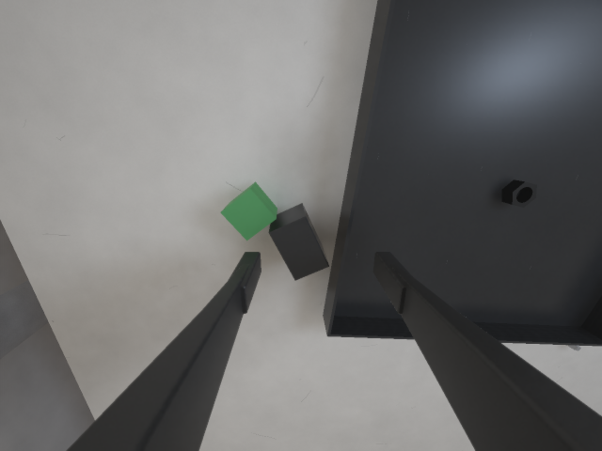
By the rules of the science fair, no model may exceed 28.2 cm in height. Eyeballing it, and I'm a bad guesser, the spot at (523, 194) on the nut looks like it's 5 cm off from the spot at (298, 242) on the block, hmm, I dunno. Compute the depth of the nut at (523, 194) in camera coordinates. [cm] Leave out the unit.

19.2

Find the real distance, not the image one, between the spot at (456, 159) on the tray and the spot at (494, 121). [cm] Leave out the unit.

3.5

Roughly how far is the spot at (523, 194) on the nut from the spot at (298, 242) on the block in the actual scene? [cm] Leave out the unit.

19.3

